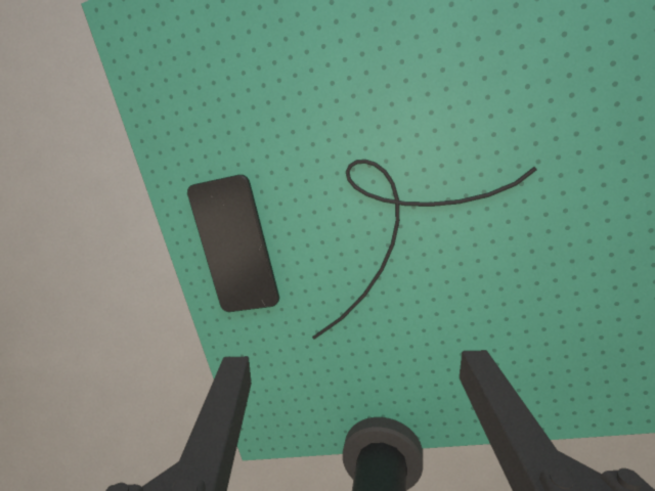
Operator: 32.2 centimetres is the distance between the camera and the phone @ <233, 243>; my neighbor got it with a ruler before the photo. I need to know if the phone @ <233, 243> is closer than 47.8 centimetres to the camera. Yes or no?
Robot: yes
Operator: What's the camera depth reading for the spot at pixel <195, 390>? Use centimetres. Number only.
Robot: 114.7
